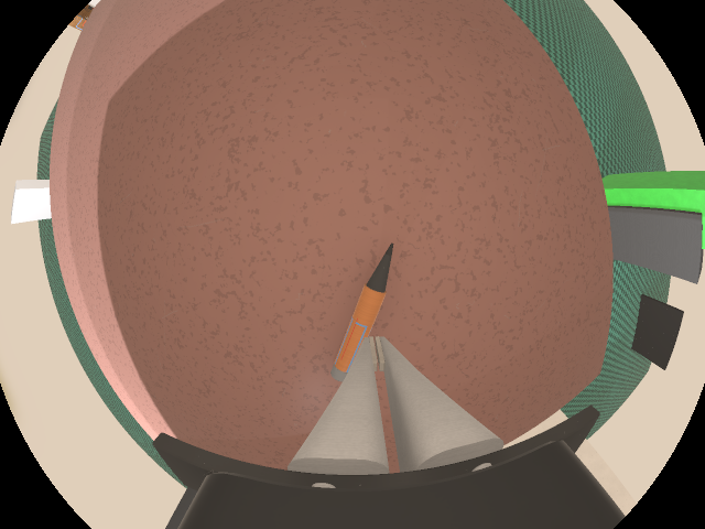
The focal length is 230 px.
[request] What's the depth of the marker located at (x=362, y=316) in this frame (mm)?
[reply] 151
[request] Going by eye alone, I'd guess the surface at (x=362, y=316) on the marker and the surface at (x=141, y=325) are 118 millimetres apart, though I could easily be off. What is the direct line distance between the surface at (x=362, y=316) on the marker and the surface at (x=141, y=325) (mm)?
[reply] 252
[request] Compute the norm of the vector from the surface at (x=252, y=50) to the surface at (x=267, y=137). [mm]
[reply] 98
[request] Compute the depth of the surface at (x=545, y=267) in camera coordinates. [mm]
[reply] 157
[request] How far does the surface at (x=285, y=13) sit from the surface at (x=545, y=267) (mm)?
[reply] 336
